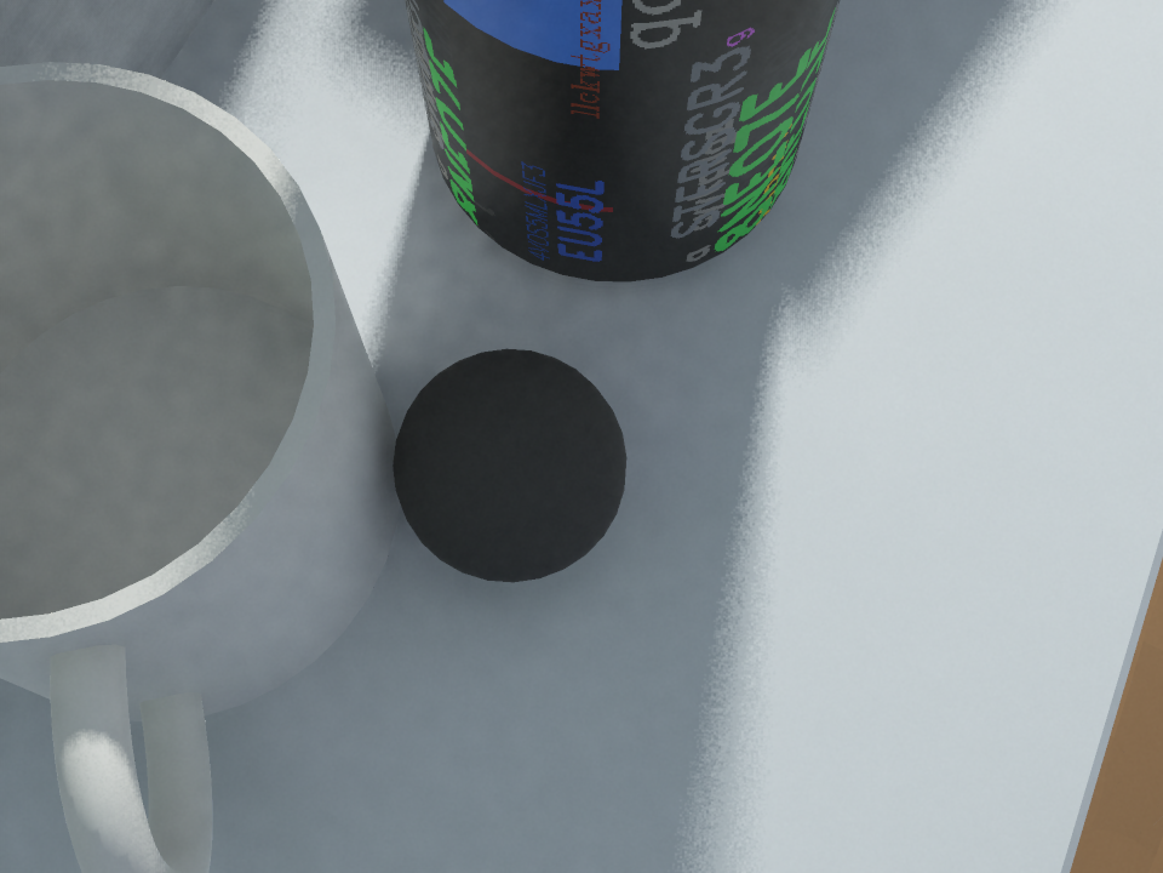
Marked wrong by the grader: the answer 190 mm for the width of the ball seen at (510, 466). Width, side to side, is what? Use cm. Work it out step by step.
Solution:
Depth ≈ 24.2 cm
Opposite edges: (393, 465), (625, 465)
Size in the image = 625 - 393 = 232 px
Focal length ≈ 1460 px
Real size = depth × size in the image / focal length = 24.2 × 232 / 1460 = 3.8 cm
